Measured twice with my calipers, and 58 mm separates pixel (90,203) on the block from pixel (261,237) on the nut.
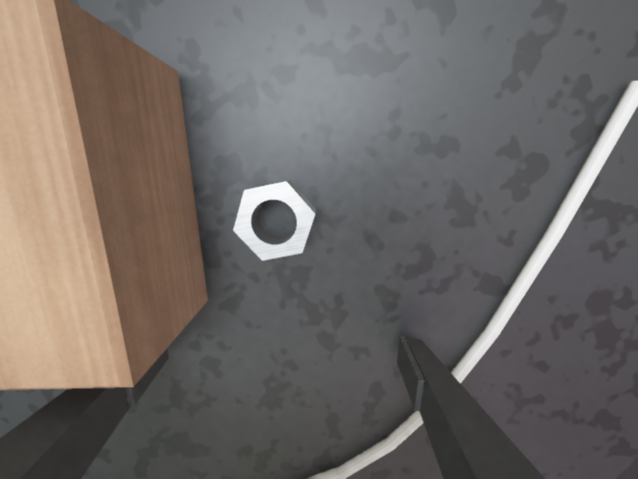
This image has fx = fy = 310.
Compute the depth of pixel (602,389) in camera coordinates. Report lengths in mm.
144
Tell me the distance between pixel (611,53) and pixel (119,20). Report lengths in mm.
179
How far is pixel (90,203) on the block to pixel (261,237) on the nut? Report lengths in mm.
58
